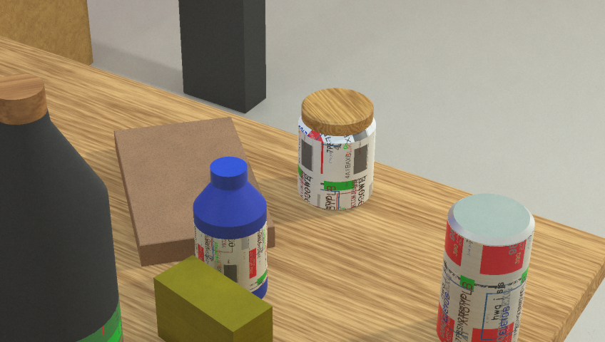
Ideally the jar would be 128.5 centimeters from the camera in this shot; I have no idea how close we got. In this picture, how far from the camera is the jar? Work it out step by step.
Physical span: about 7.0 cm
Edge pixels: (298, 148), (374, 150)
Span in the image = sqrt((374 - 298)^2 + (150 - 148)^2) = 76 px
Focal length: about 1120 px
Depth = focal length * physical span / span in the image = 1120 * 7.0 / 76 = 103.2 cm
